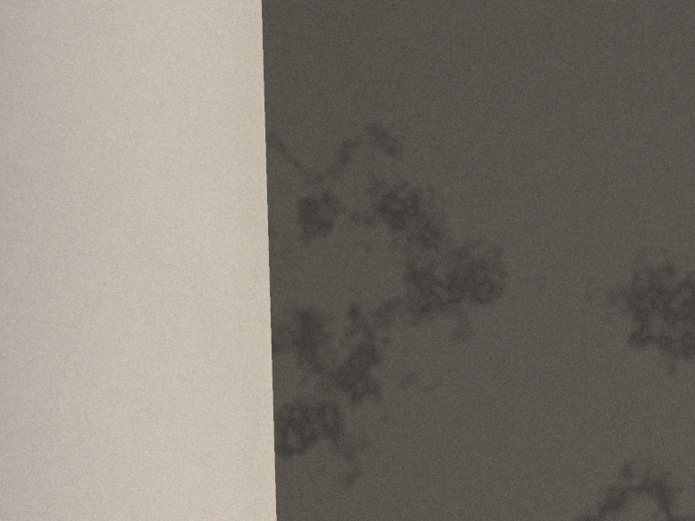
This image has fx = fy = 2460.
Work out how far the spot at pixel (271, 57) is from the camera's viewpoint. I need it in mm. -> approximately 614 mm
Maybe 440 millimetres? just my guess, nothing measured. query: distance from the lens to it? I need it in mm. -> approximately 614 mm
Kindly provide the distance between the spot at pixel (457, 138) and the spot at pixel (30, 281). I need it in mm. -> approximately 308 mm
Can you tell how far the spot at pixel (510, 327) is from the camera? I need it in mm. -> approximately 602 mm
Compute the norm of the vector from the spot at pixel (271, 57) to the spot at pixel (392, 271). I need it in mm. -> approximately 62 mm
